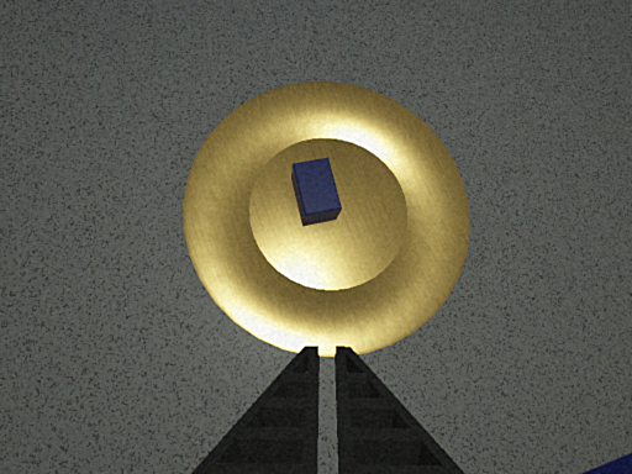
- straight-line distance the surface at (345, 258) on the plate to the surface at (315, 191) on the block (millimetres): 61
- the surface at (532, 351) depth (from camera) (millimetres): 277
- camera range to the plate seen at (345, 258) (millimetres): 276
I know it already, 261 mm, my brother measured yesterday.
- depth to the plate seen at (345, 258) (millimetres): 261
